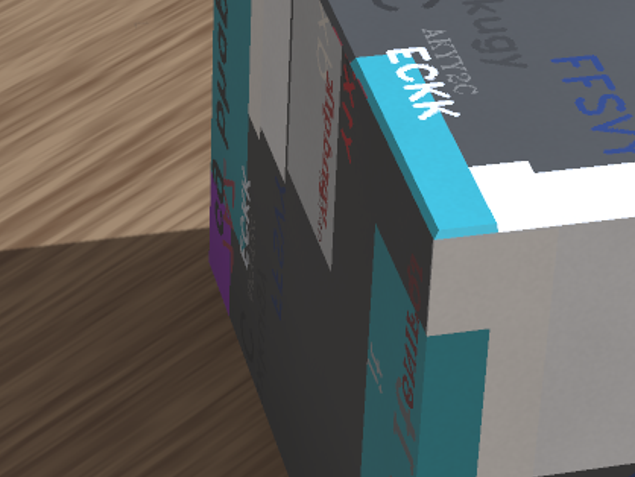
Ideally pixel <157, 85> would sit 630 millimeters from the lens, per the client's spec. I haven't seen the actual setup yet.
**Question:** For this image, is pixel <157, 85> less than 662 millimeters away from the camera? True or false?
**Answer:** true

